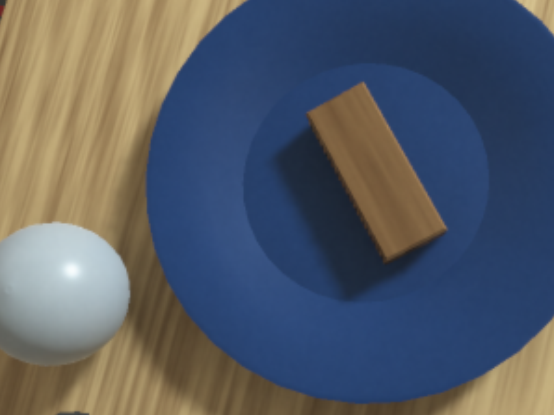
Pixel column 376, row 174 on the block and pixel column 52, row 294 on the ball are 0.15m apart.
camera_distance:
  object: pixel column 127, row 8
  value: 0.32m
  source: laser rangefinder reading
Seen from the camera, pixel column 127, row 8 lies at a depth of 0.32m.
